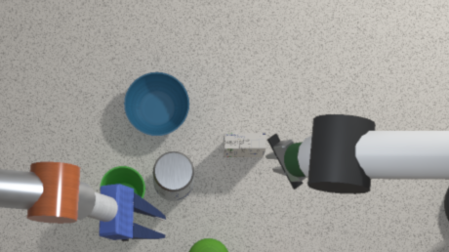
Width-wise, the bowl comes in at 0.4 feet.
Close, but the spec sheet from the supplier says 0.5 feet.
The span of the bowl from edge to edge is 0.5 feet.
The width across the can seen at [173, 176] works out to 0.3 feet.
